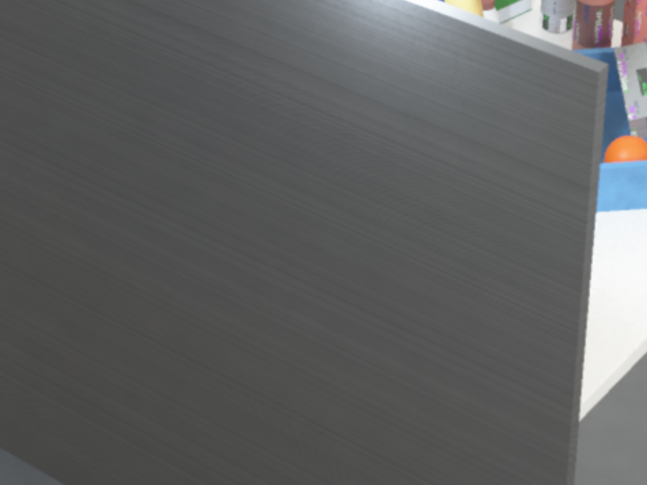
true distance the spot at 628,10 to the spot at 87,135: 0.84 m
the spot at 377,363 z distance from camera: 2.84 m
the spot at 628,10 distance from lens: 3.23 m
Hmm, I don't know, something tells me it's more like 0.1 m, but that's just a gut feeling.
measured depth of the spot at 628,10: 3.23 m
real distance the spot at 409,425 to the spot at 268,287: 0.26 m
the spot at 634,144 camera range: 3.01 m
